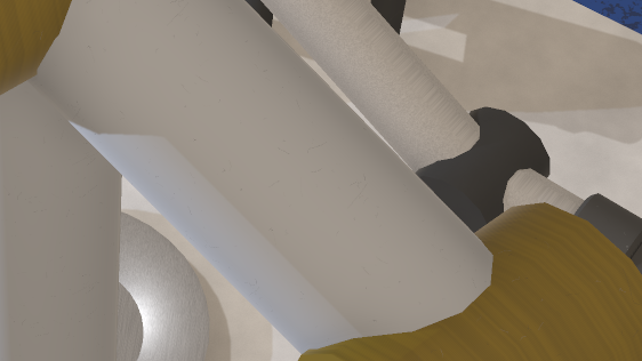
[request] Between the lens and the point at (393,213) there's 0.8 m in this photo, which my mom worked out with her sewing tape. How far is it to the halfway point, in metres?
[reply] 0.4 m.
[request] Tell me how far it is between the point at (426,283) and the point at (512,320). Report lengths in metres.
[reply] 0.036 m.
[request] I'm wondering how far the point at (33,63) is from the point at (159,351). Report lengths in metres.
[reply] 0.625 m.
